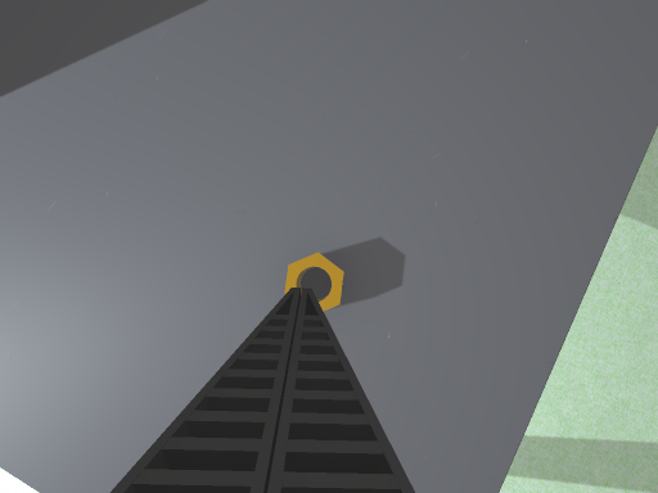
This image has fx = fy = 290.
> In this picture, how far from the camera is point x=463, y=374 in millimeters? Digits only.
203
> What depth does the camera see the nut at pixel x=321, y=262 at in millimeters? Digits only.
196
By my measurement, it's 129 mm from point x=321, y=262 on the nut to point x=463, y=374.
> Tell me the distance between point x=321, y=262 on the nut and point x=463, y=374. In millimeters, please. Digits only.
129
